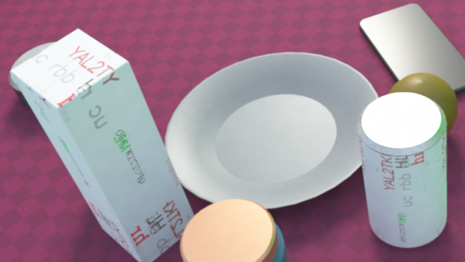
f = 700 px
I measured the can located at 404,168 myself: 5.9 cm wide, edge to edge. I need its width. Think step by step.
True span ≈ 5.9 cm (from the question)
No estimate is needed, so the answer is 5.9 cm.
